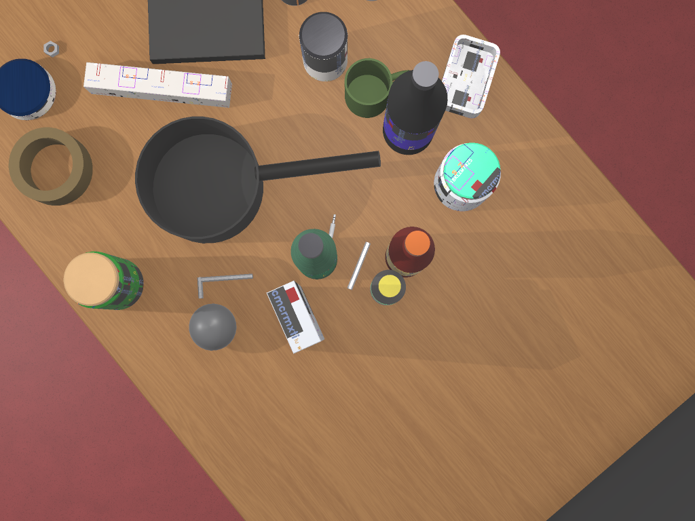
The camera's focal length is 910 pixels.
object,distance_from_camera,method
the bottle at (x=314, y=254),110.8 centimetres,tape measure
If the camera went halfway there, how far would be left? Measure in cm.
Going by the figure you gave, it's 55.4 centimetres.
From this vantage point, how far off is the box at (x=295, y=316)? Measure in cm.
The depth is 114.9 centimetres.
